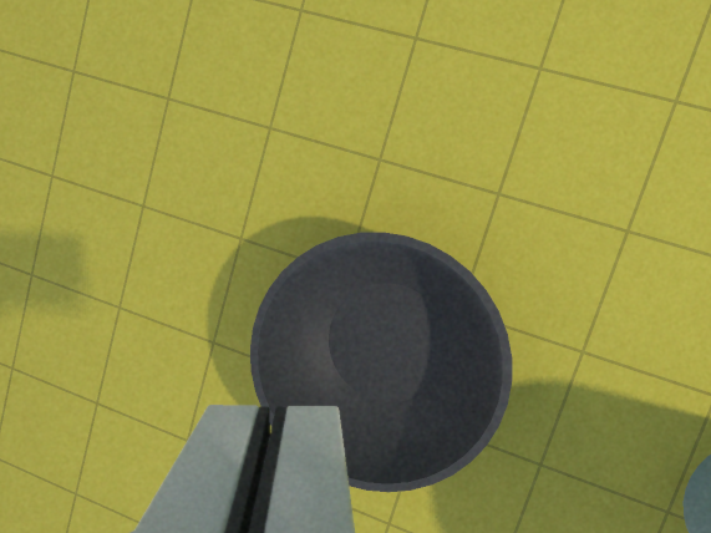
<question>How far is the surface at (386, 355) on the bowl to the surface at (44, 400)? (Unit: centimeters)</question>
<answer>16.7</answer>
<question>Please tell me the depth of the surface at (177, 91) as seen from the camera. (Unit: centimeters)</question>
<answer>23.2</answer>
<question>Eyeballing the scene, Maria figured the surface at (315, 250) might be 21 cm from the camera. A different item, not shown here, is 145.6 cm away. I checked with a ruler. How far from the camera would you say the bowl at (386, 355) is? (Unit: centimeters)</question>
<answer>22.2</answer>
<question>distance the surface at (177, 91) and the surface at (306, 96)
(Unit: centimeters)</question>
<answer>5.7</answer>
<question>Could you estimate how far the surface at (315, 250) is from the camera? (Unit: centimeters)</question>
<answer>19.1</answer>
